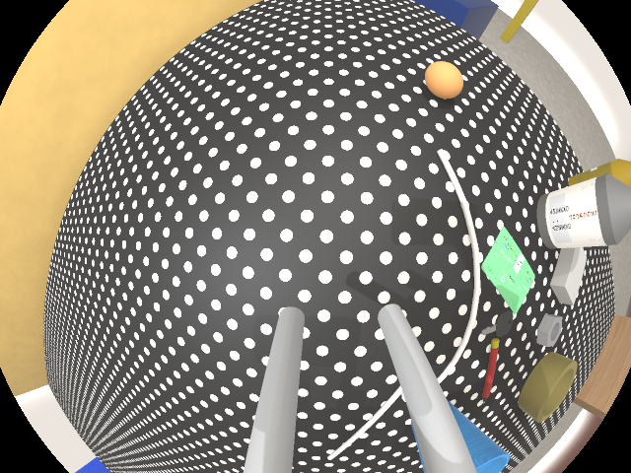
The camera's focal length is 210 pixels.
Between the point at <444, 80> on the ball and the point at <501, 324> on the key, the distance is 25.1 centimeters.
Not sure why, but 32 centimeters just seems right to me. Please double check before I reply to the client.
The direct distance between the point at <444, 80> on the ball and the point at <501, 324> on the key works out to 25.1 centimeters.
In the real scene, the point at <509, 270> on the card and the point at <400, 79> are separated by 23.4 centimeters, point to point.
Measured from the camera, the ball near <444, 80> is 13.8 centimeters away.
